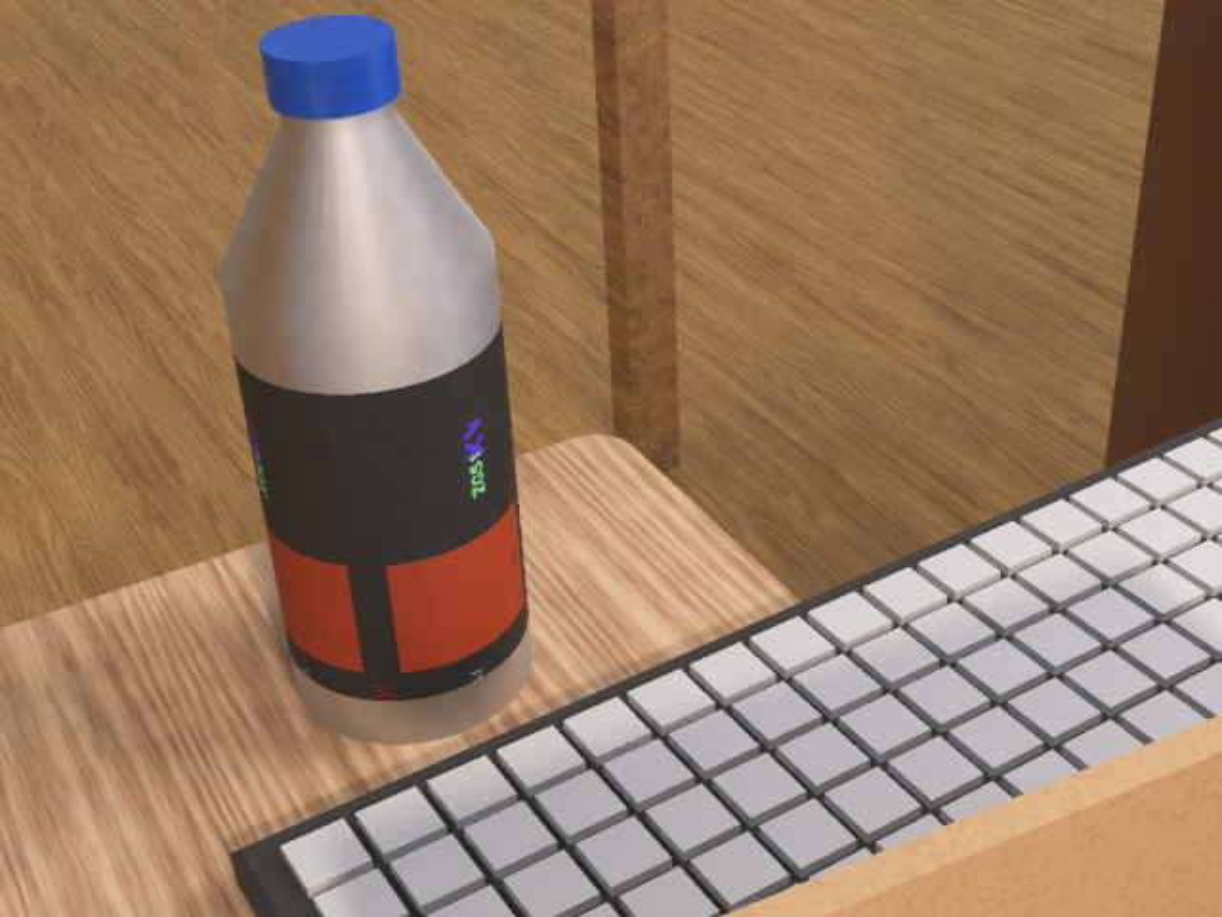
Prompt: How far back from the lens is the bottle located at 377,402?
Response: 39.8 centimeters, roughly.

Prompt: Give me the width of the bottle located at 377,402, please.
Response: 6.3 centimeters wide.

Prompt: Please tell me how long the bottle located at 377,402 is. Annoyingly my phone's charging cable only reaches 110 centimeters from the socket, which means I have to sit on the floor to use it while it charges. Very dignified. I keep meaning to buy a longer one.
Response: around 18.5 centimeters

